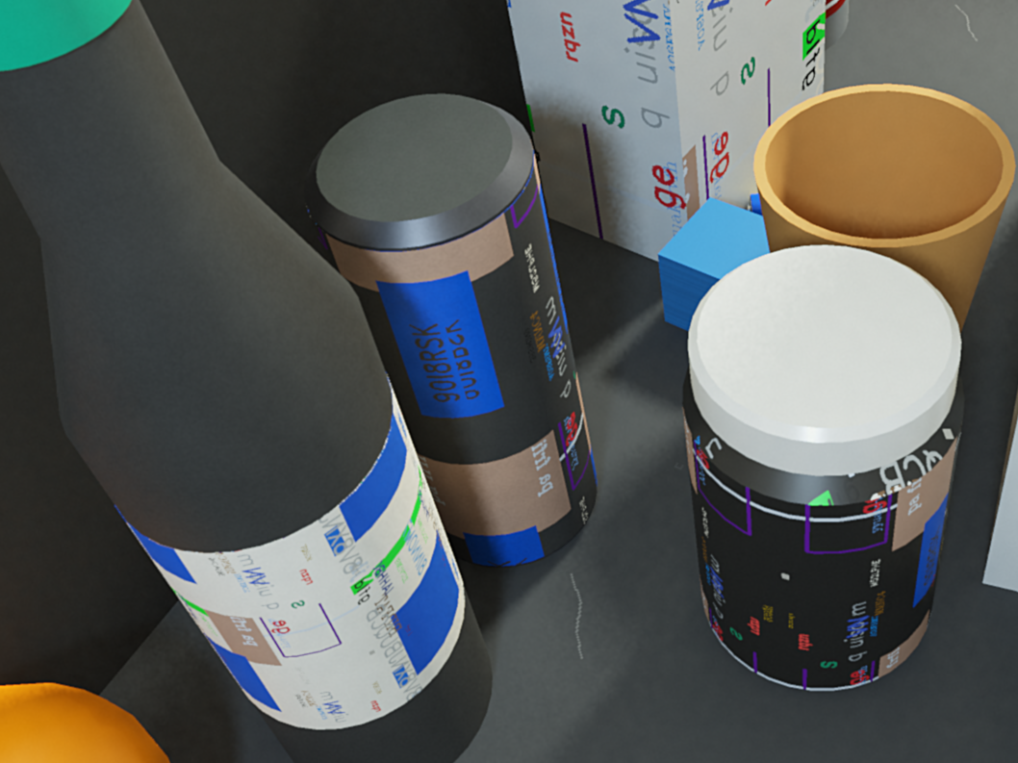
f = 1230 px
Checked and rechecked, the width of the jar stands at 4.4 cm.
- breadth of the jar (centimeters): 4.4
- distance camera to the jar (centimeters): 19.1
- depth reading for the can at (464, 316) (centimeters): 21.5
